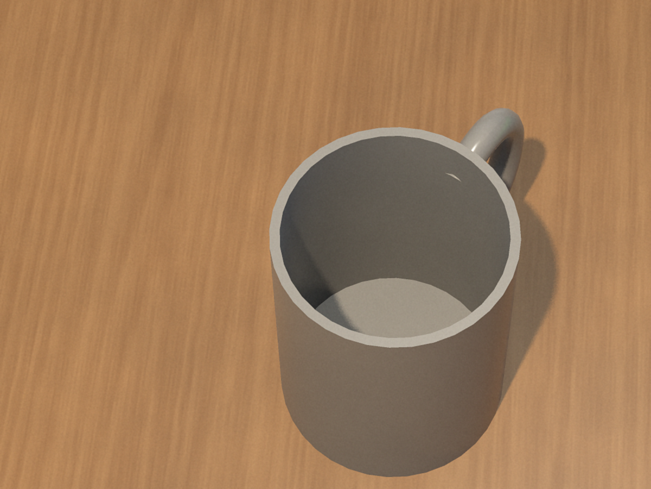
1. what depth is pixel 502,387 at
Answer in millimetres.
688
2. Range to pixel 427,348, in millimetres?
603
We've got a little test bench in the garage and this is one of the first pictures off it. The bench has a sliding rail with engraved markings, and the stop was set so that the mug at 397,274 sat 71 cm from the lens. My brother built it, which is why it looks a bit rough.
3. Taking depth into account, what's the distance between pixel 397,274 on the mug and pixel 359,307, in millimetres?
17
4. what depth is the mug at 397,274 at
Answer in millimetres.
710
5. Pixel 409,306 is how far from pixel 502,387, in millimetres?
43
